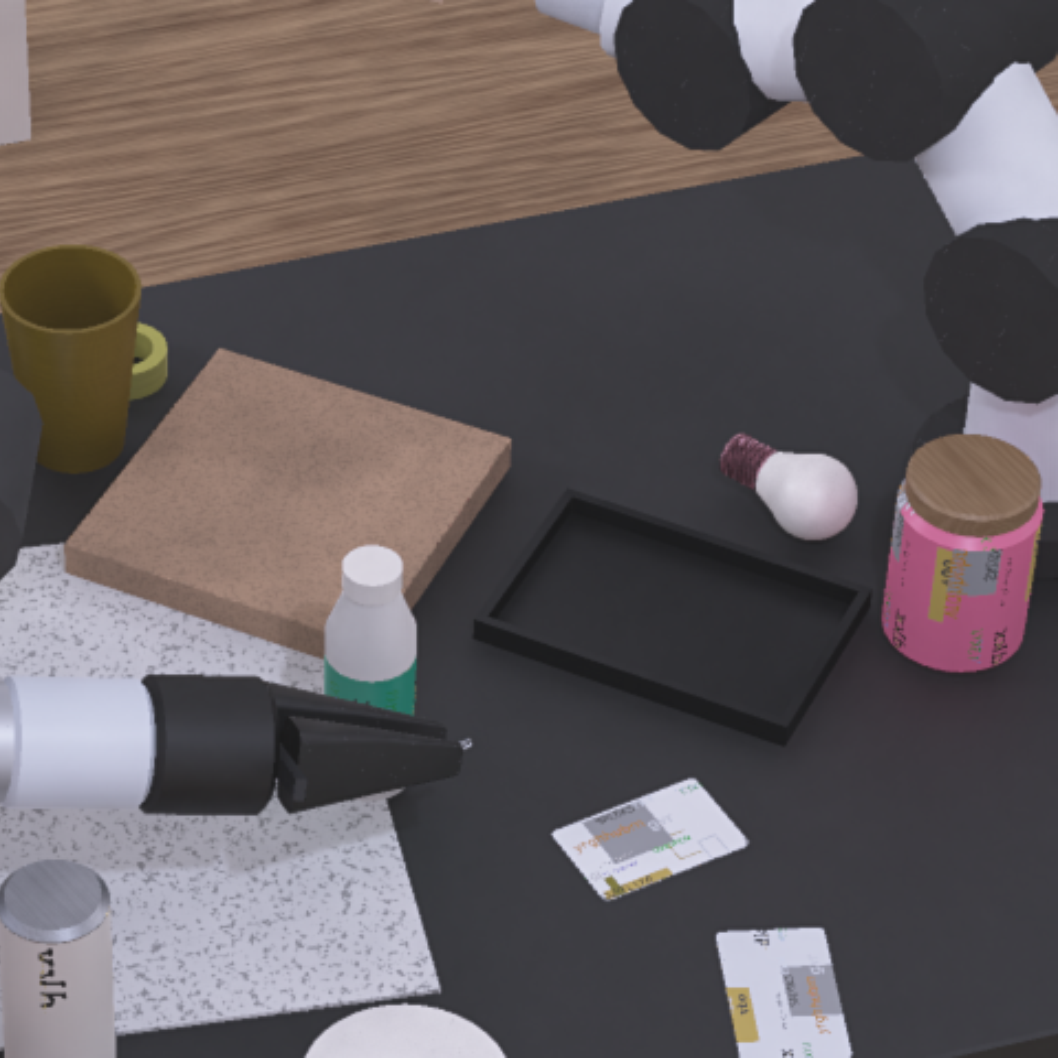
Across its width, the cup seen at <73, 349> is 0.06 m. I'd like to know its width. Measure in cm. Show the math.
Physical size: about 6.0 cm, as given
So the width is 6.0 cm.
